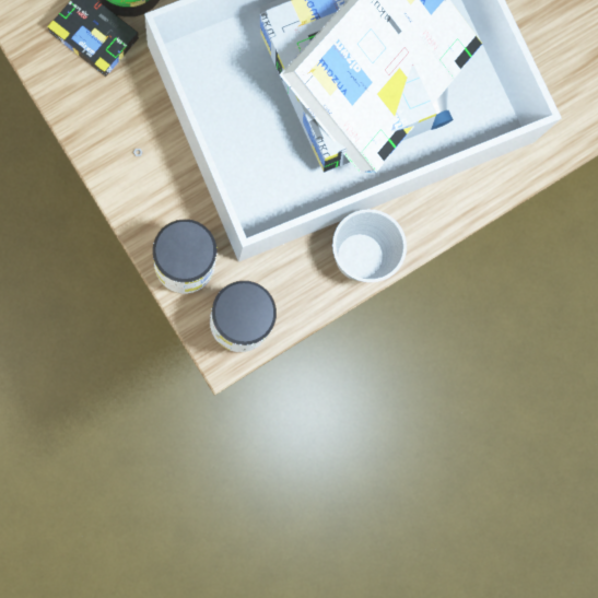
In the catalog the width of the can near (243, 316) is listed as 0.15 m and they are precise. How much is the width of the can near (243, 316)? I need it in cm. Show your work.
Real size = 15.0 cm (as stated)
No estimate is needed, so the answer is 15.0 cm.
